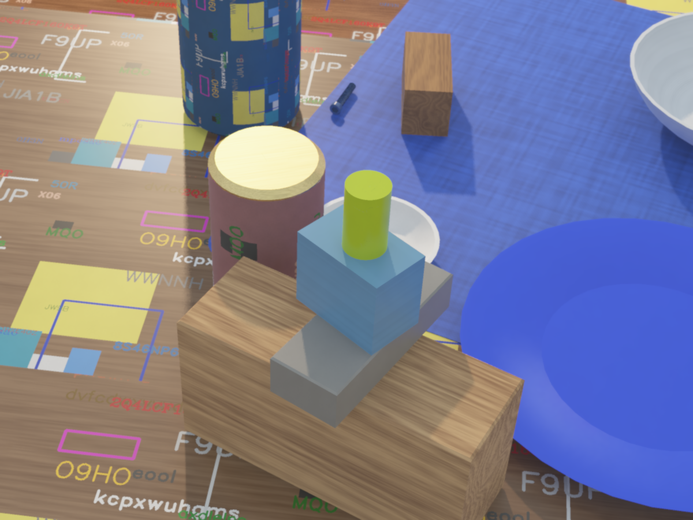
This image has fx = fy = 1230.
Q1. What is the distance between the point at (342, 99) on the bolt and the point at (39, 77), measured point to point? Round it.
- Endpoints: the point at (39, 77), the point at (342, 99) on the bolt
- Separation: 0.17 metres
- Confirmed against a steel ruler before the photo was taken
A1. 0.17 metres

